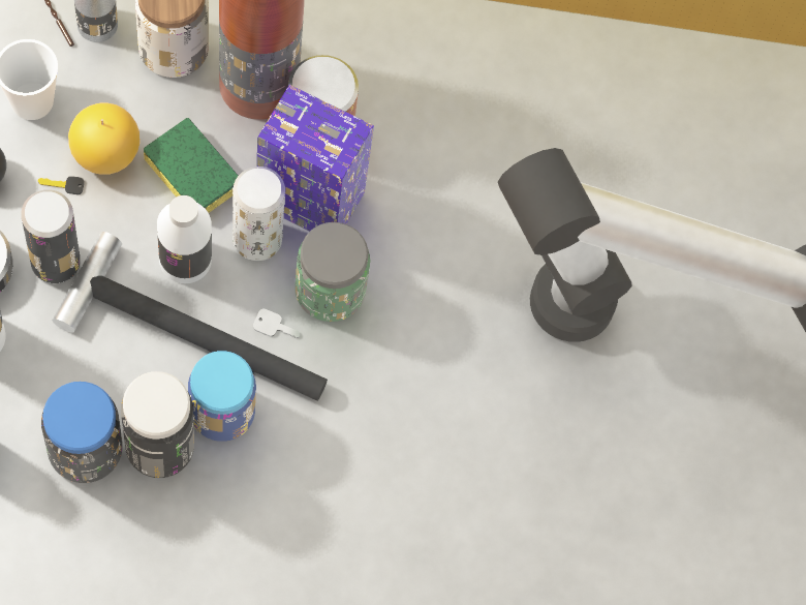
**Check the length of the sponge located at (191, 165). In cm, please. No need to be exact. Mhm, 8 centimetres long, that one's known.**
8 centimetres

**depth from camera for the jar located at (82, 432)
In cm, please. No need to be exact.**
about 175 centimetres

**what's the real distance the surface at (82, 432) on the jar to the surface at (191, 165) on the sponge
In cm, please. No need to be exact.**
about 28 centimetres

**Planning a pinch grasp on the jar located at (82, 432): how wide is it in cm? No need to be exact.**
about 6 centimetres

